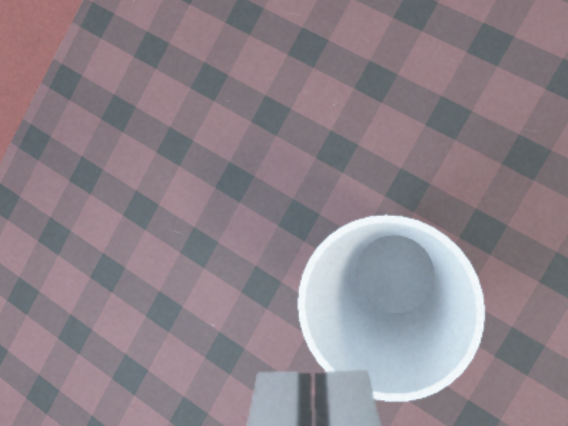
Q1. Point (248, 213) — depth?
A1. 33.3cm

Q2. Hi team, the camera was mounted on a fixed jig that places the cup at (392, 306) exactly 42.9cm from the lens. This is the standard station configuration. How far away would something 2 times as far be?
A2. 85.8cm

